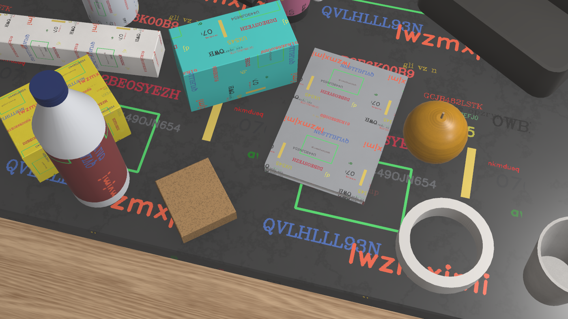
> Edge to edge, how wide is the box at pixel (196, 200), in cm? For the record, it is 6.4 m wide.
That 6.4 m doesn't fit this picture. I'd estimate 6.4 cm.
